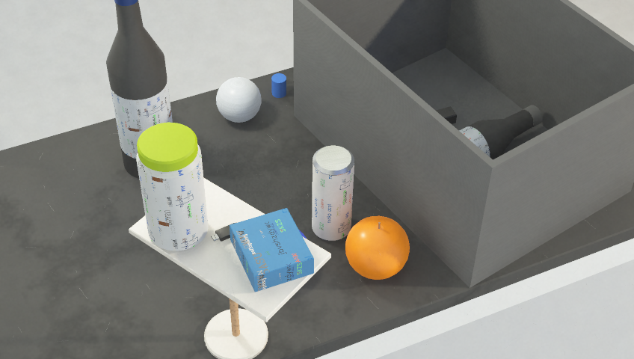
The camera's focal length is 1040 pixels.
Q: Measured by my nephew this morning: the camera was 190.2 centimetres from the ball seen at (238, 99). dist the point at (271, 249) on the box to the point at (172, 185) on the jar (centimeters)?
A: 16.4 centimetres
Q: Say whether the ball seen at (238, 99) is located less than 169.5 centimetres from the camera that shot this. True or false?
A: False
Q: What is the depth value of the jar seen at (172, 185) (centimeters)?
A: 134.1 centimetres
